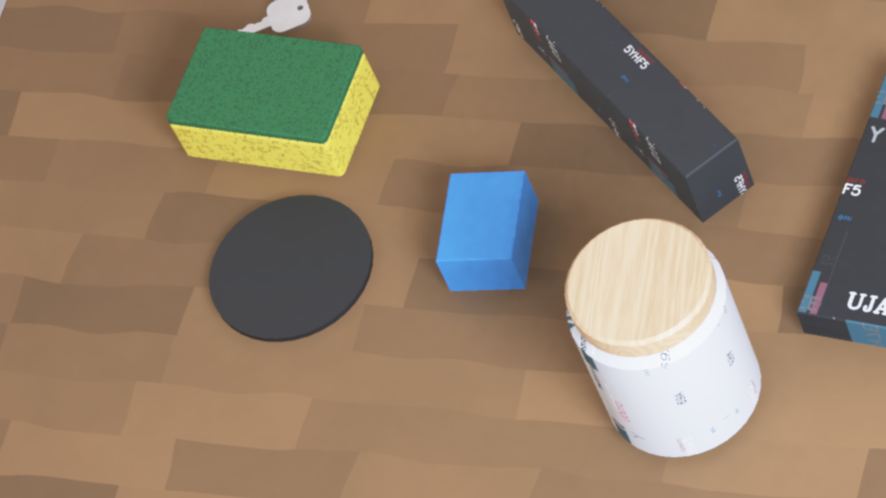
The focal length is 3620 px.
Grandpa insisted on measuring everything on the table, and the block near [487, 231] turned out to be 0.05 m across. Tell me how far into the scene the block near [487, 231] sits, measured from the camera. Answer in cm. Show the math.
Actual span ~ 5.0 cm (your figure)
Edge pixels: (442, 224), (533, 237)
Span in the image = sqrt((533 - 442)**2 + (237 - 224)**2) = 92 px
Depth = focal length * actual span / span in the image = 3620 * 5.0 / 92 = 196.7 cm
